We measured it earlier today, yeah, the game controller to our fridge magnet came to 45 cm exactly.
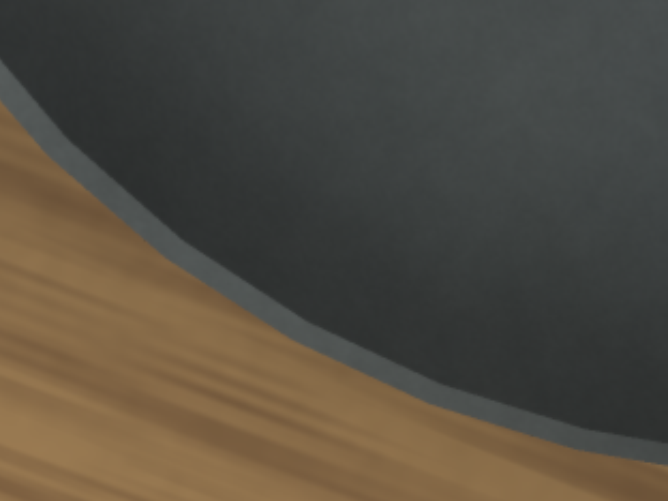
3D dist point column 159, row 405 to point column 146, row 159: 8.7 cm
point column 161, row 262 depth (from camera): 20.3 cm
